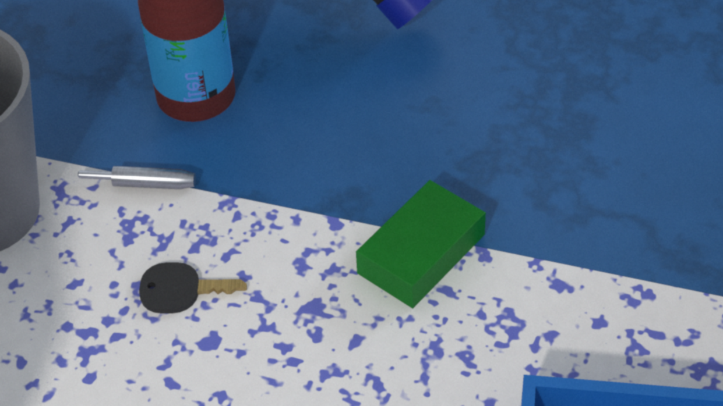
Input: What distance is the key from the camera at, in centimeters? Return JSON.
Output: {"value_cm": 73.2}
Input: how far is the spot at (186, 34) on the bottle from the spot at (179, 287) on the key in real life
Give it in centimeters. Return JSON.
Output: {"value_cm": 12.6}
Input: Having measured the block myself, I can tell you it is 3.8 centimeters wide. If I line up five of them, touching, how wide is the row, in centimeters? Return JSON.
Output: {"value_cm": 19}
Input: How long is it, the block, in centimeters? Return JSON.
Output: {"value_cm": 6}
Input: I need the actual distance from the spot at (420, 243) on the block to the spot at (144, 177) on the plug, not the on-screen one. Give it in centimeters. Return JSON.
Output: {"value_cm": 14.8}
